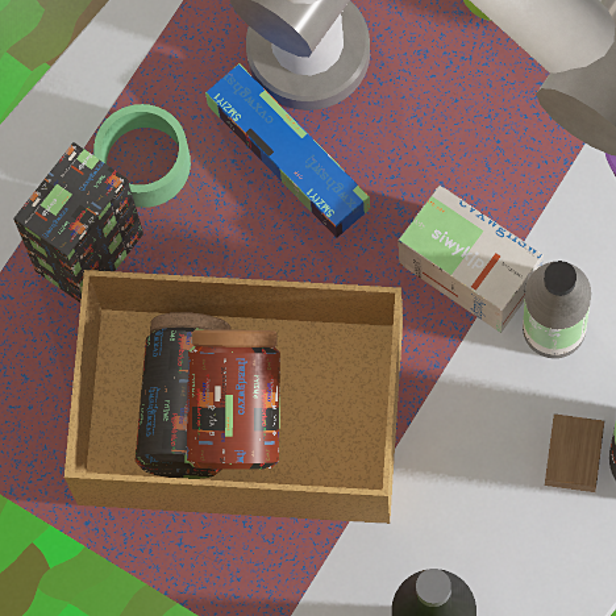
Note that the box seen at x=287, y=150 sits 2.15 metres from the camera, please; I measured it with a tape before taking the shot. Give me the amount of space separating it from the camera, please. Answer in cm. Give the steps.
Distance = 215.0 cm, as given
No estimate is needed, so the answer is 215.0 cm.
